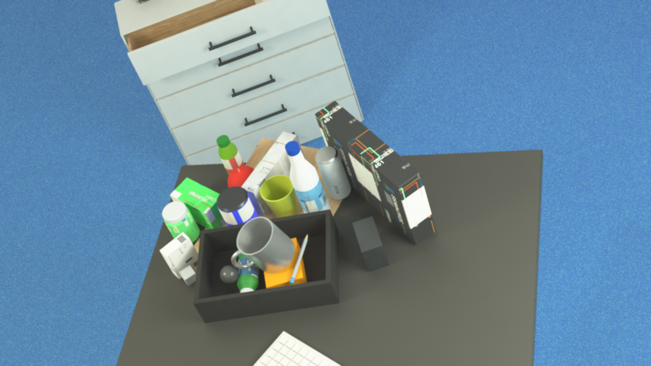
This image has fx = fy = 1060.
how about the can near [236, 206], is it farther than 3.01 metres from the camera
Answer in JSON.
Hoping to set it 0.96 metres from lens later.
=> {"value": false}
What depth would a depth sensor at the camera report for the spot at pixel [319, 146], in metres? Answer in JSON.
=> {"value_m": 3.76}
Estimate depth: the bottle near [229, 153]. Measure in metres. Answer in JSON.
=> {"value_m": 2.5}
